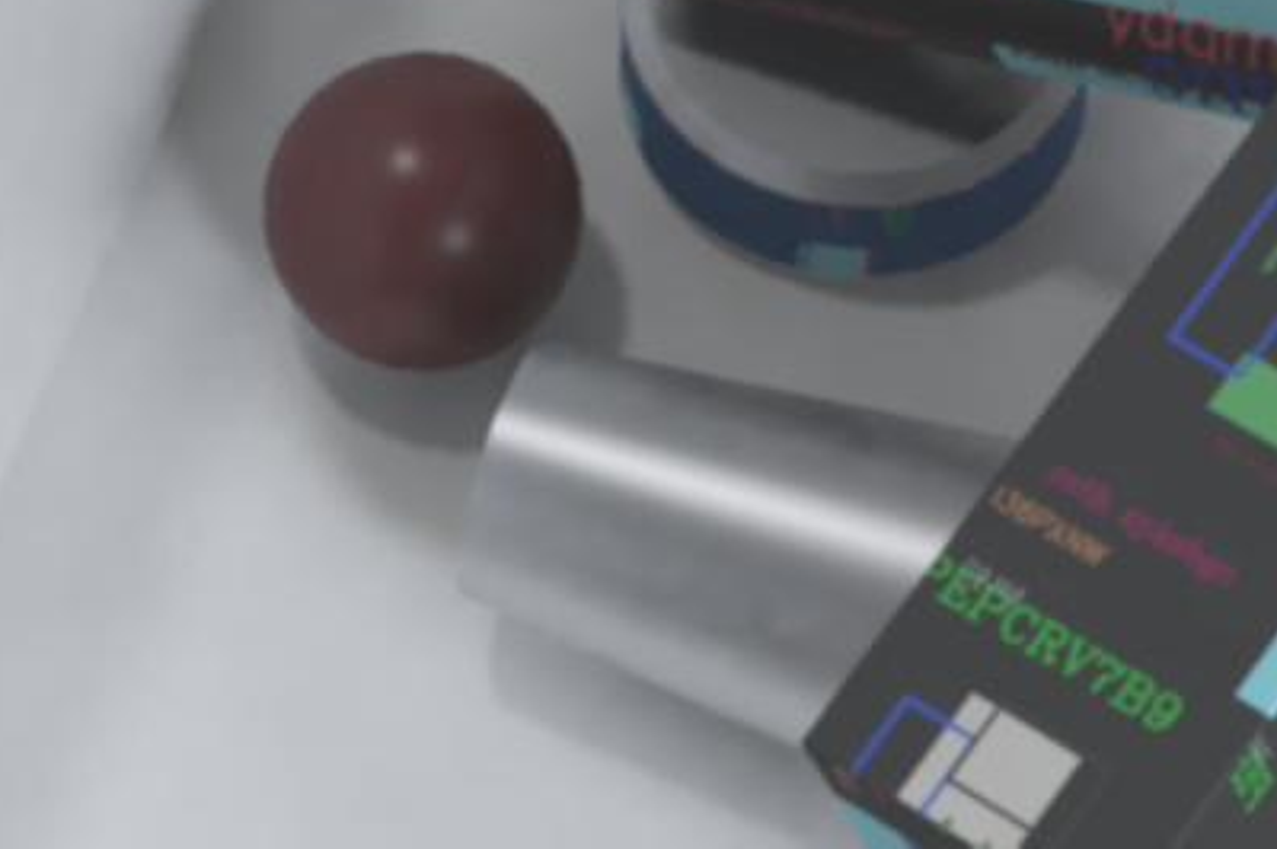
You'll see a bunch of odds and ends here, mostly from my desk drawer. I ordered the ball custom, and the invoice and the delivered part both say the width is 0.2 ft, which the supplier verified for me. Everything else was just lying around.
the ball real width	0.2 ft.
